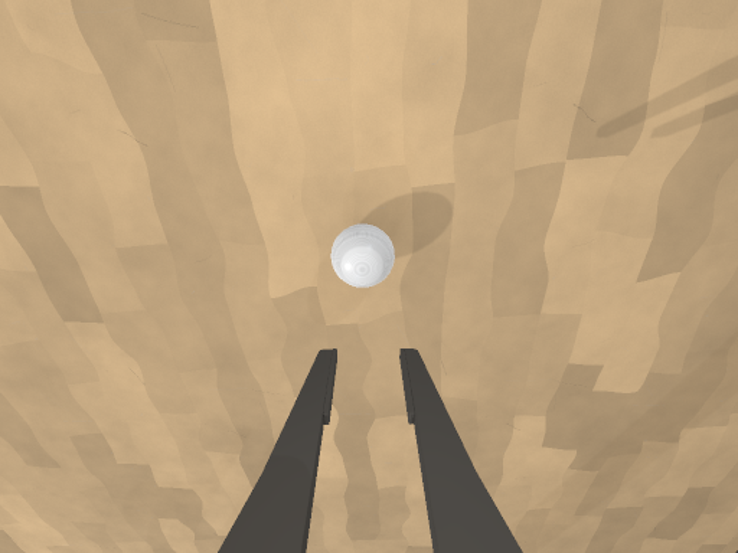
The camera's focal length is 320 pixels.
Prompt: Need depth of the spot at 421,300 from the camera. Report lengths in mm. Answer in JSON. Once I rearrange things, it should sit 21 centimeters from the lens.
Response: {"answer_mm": 256}

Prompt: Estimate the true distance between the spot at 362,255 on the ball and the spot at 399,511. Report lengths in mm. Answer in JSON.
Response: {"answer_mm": 365}

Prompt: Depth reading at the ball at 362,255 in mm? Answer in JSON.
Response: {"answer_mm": 194}

